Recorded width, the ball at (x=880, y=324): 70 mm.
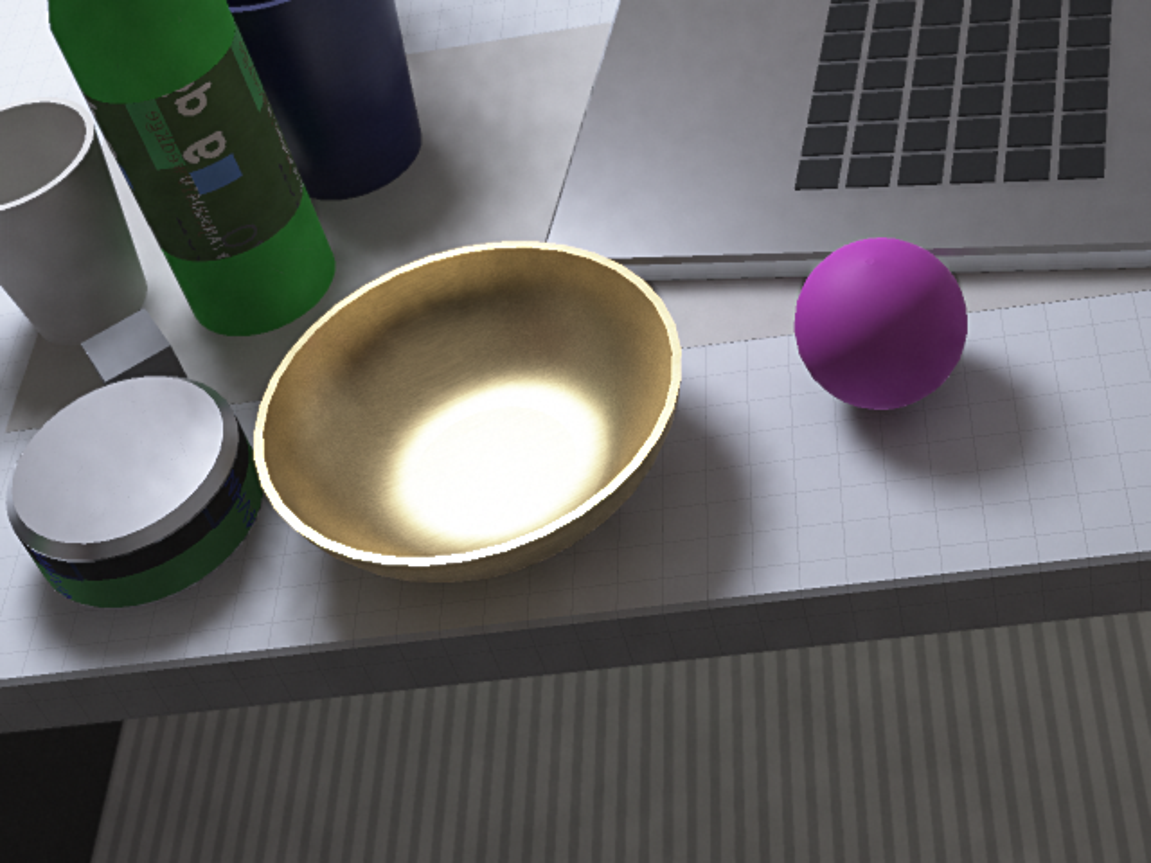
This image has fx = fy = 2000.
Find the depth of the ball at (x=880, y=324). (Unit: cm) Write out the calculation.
True span = 7.0 cm (your figure)
Edge pixels: (820, 384), (942, 262)
Span in pixels = √((942 − 820)² + (384 − 262)²) = 173 px
Depth = focal length × true span ÷ span in pixels = 2000 × 7.0 ÷ 173 = 80.9 cm
